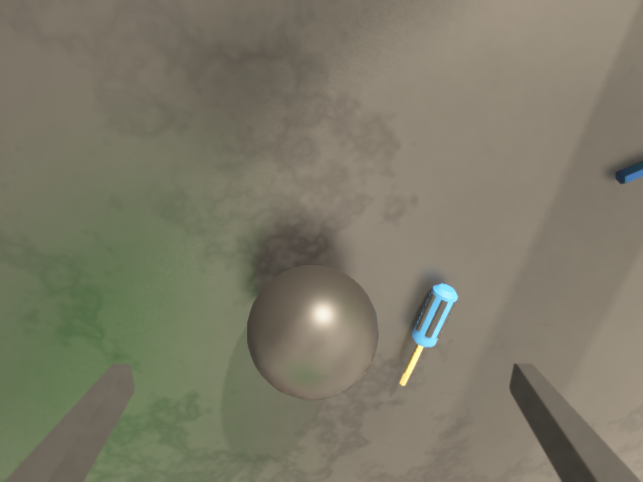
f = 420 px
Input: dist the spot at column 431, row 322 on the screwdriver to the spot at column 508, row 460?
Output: approximately 204 mm
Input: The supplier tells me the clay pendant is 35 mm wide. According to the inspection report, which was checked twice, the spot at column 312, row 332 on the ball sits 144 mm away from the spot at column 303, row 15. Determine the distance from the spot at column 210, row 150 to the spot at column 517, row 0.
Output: approximately 167 mm
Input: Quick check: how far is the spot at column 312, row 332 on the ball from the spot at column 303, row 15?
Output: 144 mm
